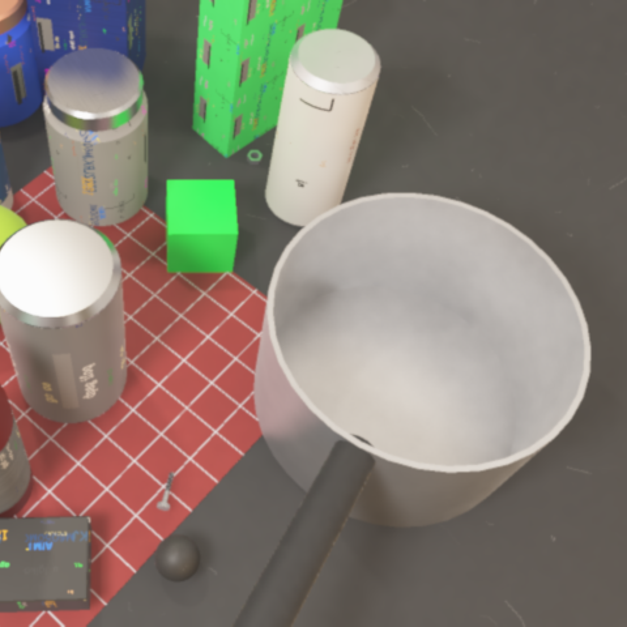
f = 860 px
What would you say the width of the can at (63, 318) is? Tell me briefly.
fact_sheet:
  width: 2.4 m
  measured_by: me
Roughly 2.4 inches. The 2.4 m figure must have the wrong number or unit.
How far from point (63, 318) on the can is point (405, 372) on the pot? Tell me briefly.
9.3 inches or so.
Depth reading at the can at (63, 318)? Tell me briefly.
I'd say 16.4 inches.
